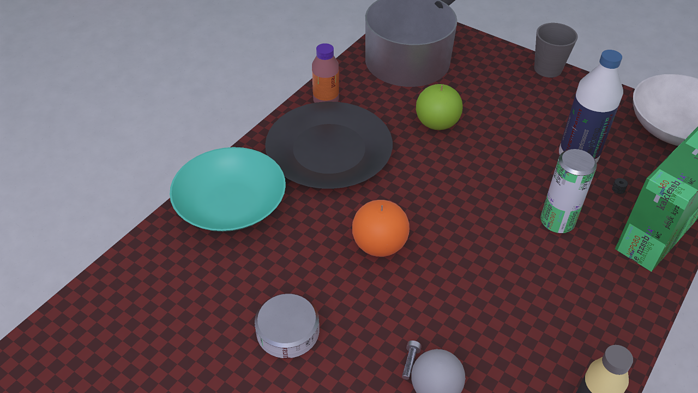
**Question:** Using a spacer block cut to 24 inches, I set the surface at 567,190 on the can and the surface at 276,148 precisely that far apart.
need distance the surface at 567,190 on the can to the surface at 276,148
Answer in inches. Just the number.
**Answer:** 24

